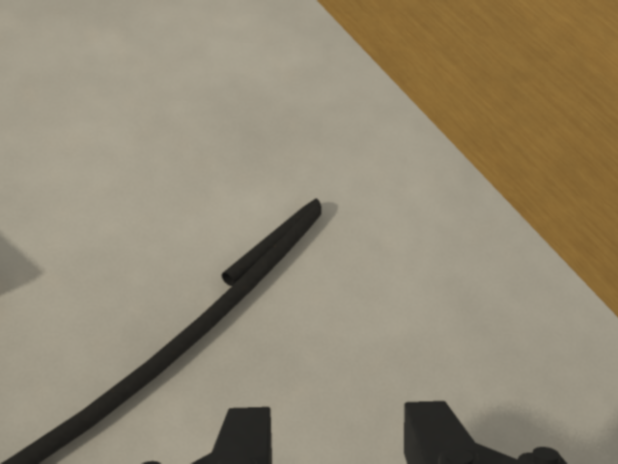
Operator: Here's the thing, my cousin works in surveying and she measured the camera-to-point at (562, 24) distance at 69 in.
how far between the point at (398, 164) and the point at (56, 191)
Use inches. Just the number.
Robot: 4.2
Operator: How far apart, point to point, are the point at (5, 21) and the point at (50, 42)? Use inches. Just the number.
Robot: 0.7
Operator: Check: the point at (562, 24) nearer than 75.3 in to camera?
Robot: yep
